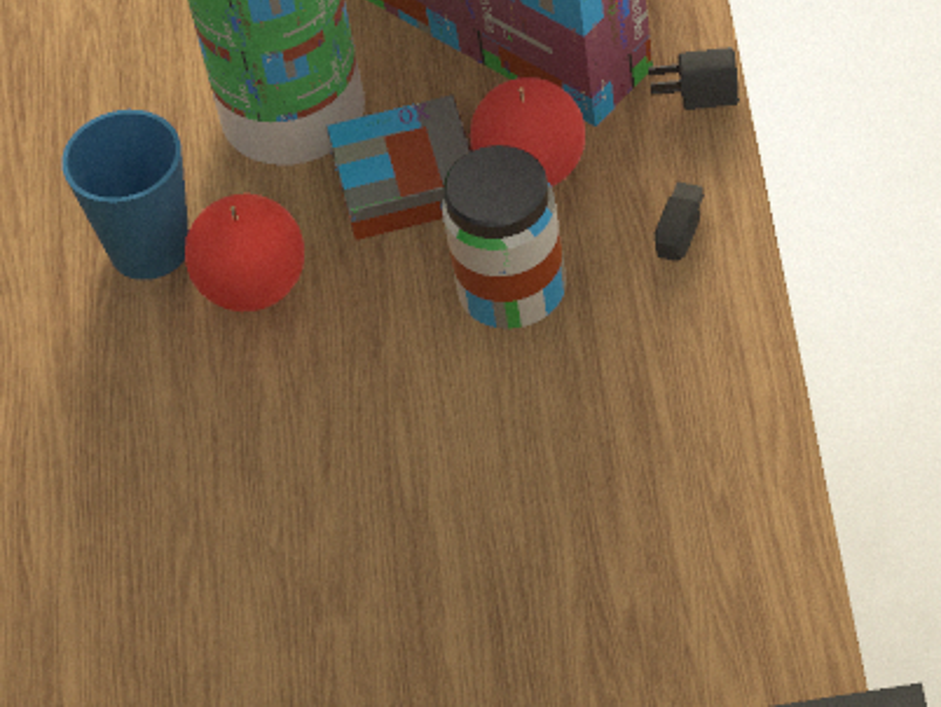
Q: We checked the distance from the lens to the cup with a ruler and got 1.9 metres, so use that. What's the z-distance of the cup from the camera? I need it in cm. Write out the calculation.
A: Depth: about 190.0 cm (given)
So the depth is 190.0 cm.
